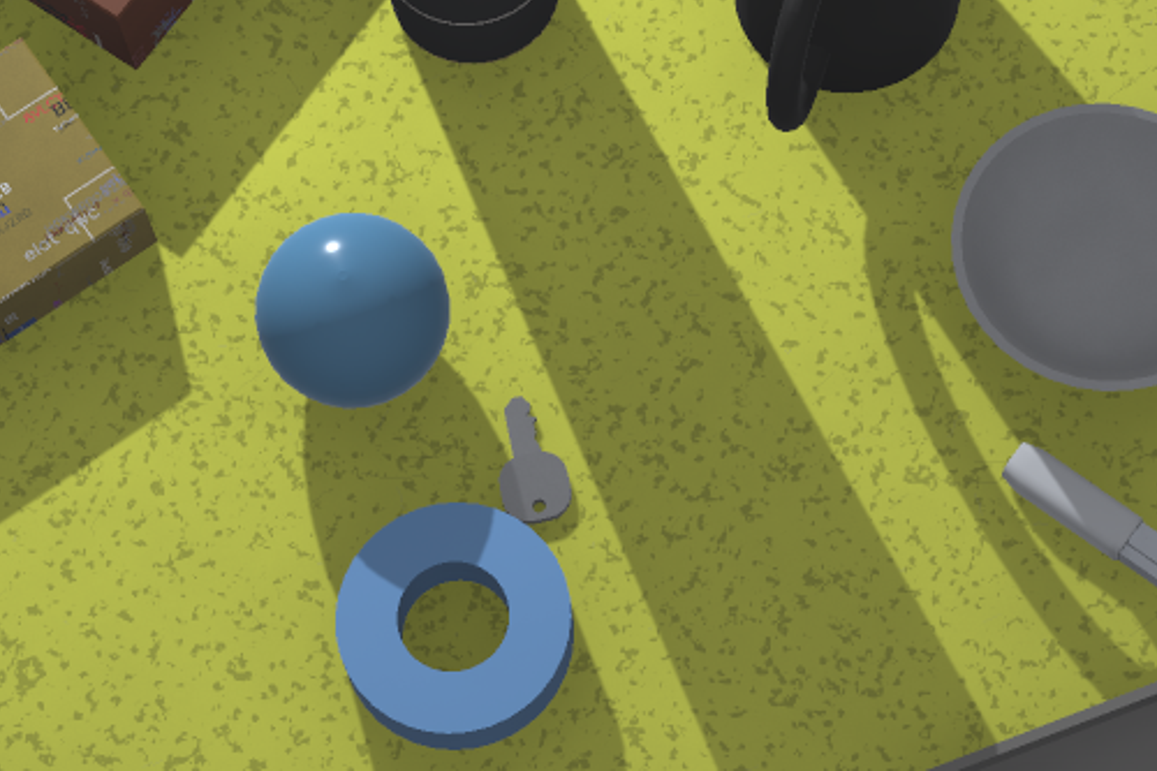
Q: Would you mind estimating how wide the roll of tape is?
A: The roll of tape has a width of 67 millimeters.
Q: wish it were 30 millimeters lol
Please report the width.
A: Measured across, the roll of tape comes to 67 millimeters.
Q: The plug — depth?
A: The distance between the lens and the plug is 1060 millimeters.
